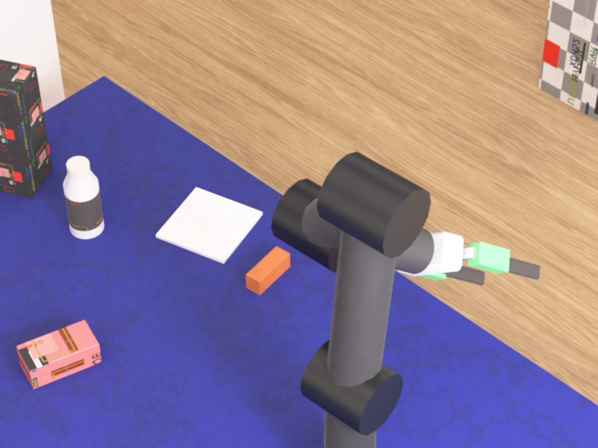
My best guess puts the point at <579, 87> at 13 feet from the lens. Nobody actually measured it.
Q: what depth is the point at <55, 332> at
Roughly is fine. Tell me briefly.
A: Close to 6 feet.
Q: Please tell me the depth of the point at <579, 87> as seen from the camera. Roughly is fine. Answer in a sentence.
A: That's 11 feet.
